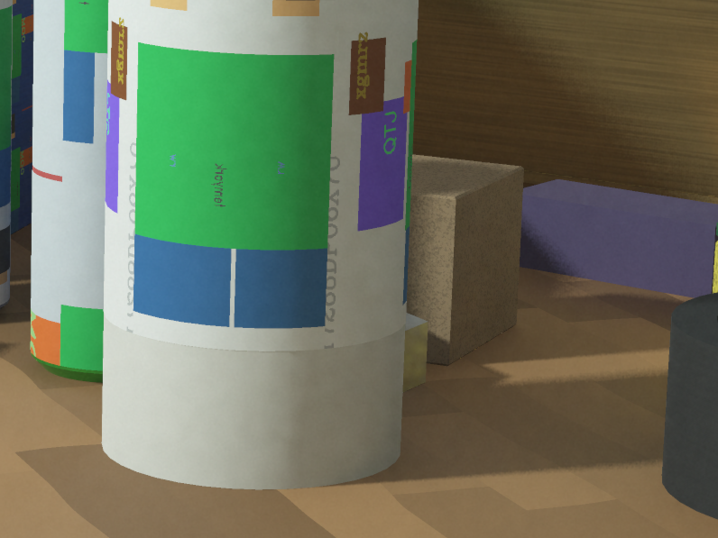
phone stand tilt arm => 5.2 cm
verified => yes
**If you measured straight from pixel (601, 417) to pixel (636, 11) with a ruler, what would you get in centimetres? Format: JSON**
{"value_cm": 32.9}

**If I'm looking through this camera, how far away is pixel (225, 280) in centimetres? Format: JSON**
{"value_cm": 79.7}

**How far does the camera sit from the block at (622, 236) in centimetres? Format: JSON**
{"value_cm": 107.5}

